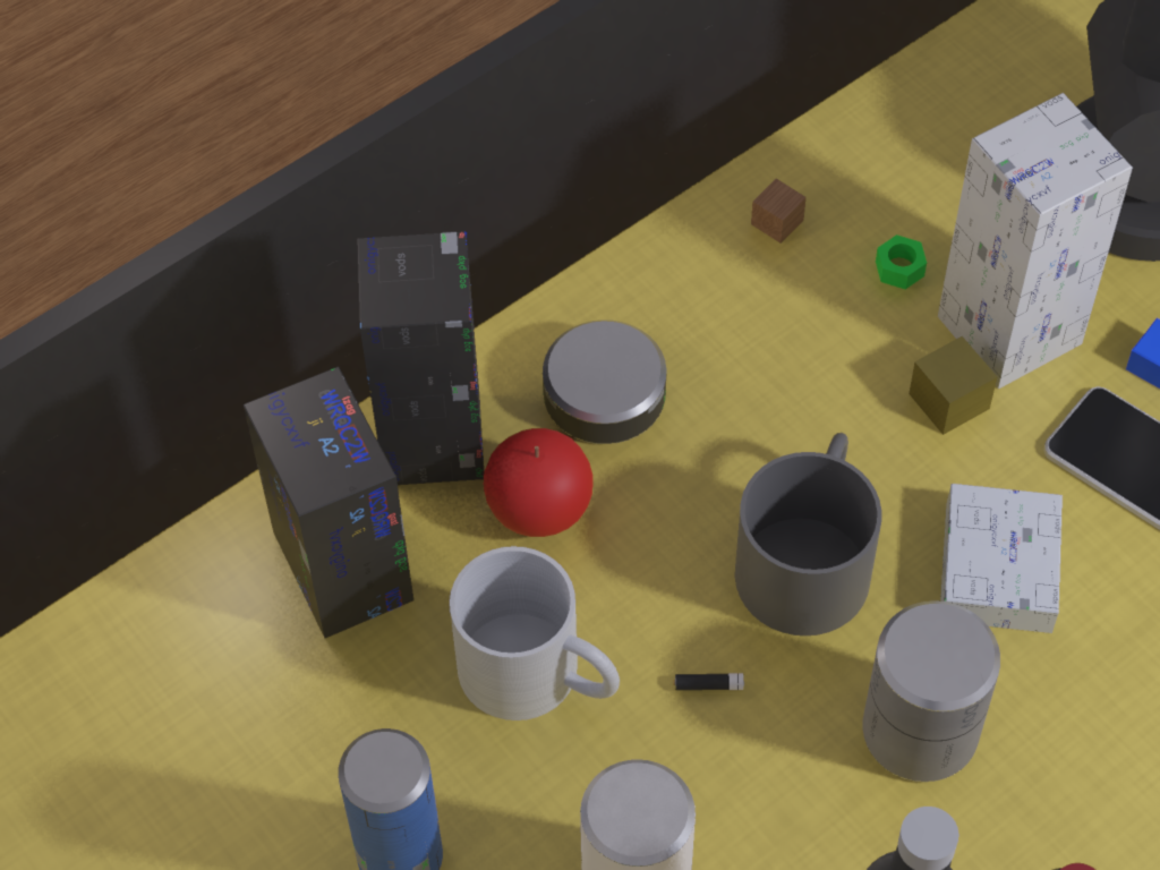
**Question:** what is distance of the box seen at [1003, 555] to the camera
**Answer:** That's 1.59m.

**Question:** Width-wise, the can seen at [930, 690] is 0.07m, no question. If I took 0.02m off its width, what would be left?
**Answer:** Going by the figure you gave, it's 0.05m.

